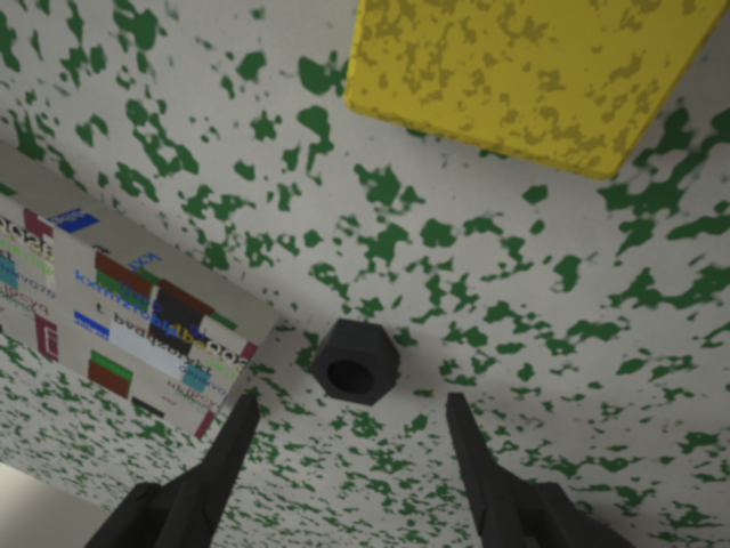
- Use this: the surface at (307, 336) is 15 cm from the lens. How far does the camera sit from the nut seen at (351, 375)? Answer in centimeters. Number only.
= 14.6
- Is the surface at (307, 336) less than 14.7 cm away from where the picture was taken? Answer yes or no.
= No.
